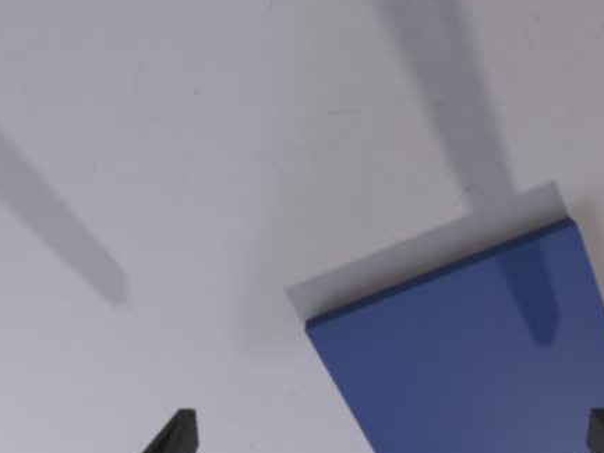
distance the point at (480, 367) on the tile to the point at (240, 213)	7 cm.
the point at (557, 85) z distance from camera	11 cm.
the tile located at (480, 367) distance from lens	13 cm.
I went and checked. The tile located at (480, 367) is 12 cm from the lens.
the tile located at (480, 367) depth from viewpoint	12 cm.
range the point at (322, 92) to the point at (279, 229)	3 cm.
